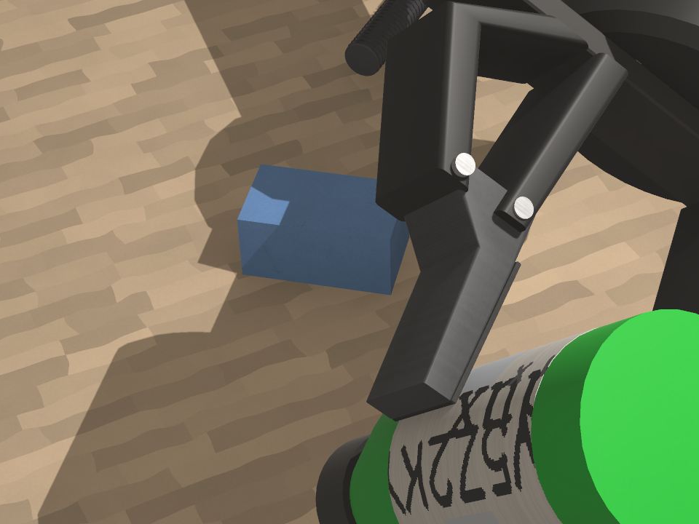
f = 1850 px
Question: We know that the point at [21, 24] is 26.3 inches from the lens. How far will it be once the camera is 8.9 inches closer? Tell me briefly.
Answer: That comes to 17.4 inches.

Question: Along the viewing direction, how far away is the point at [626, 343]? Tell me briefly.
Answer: The camera is 10.4 inches from the point at [626, 343].

